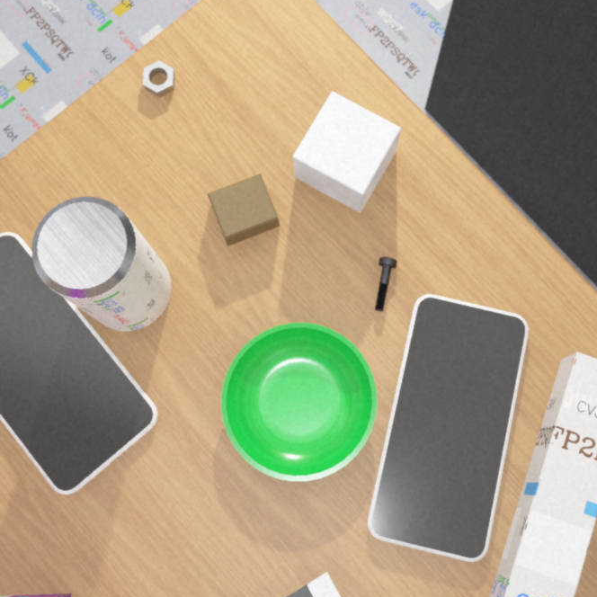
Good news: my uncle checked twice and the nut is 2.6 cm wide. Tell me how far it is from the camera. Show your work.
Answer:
True size = 2.6 cm (from the question)
Opposite edges: (144, 86), (174, 71)
Apparent size = sqrt((174 - 144)^2 + (86 - 71)^2) = 34 px
Focal length: about 1070 px
Distance from the camera = focal length * true size / apparent size = 1070 * 2.6 / 34 = 81.8 cm
